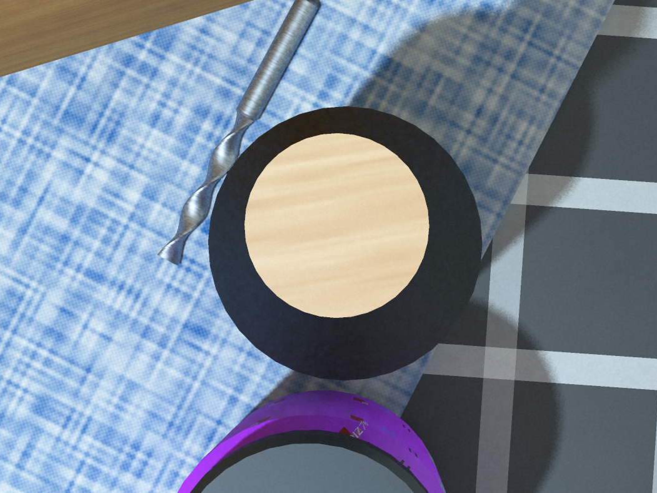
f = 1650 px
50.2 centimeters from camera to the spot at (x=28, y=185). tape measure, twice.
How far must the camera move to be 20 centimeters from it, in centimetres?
30.2
